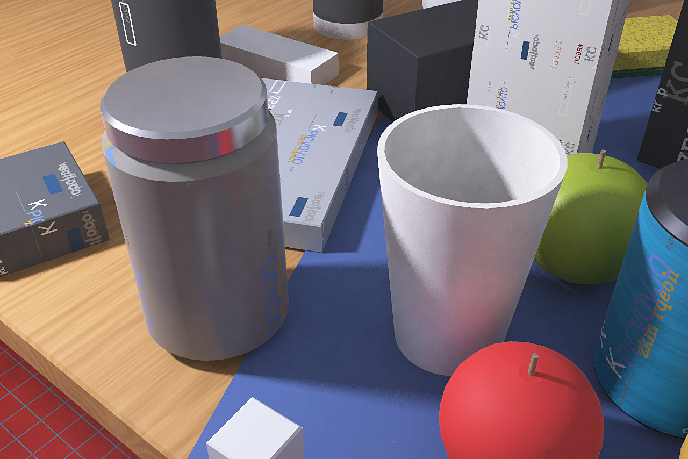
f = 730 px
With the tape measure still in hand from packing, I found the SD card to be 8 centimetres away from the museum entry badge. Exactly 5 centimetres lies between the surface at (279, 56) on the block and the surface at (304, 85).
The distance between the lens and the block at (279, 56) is 51 centimetres.
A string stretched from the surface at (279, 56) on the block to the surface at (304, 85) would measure 5 centimetres.
